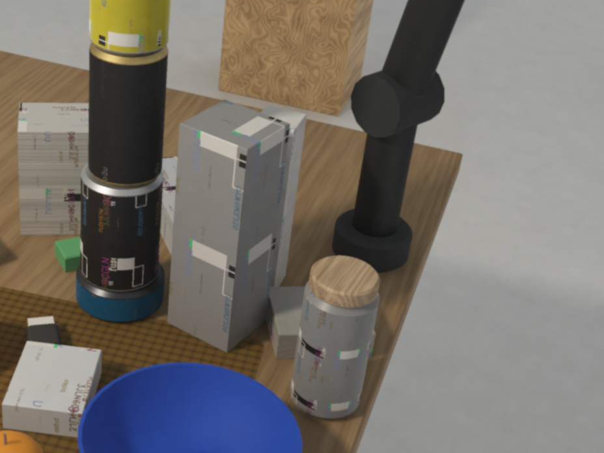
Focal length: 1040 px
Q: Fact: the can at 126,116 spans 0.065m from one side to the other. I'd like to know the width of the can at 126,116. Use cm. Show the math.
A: True span = 6.5 cm (from the question)
So the width is 6.5 cm.
